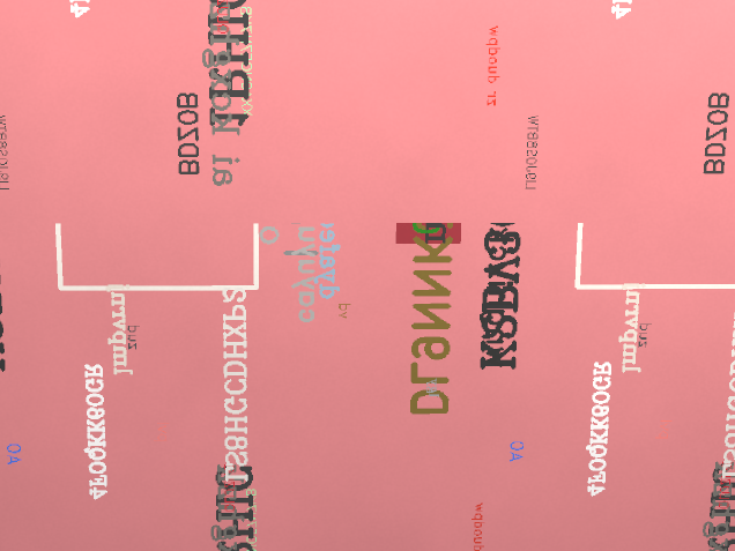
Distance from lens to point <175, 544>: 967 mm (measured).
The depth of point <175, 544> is 967 mm.
